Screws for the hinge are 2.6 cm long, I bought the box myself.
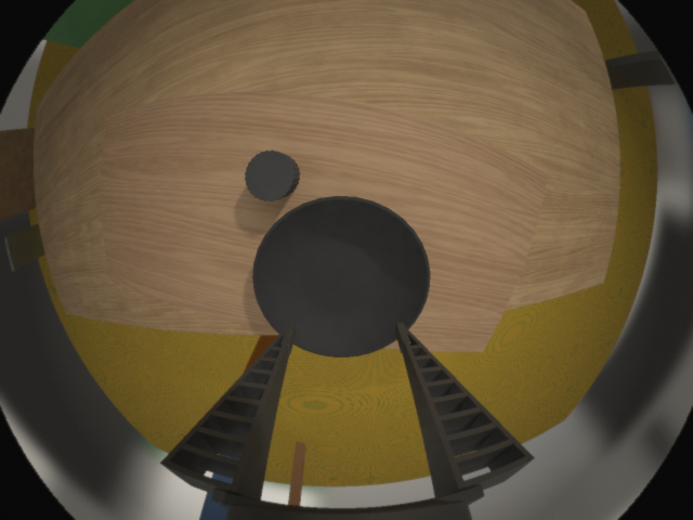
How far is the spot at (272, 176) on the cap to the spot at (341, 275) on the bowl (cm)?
12.6
